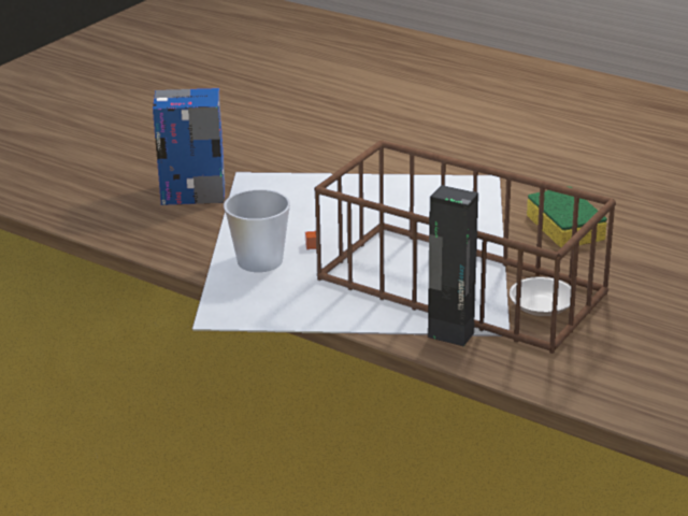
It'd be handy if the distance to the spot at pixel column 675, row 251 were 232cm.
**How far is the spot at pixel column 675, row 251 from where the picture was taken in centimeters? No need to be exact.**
207

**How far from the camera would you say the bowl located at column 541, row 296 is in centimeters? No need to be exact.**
196

